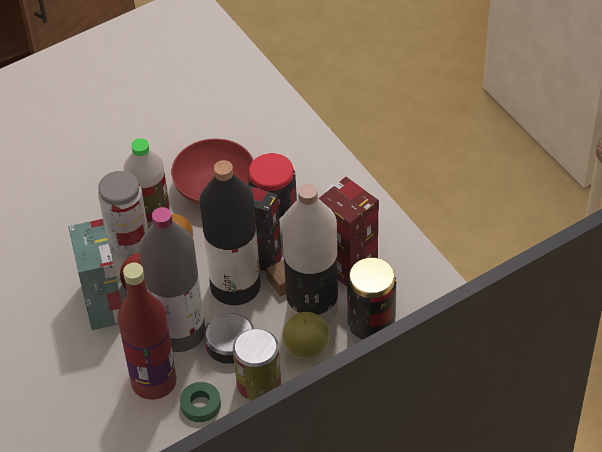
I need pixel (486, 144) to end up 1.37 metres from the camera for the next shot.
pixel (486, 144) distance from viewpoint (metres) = 4.02
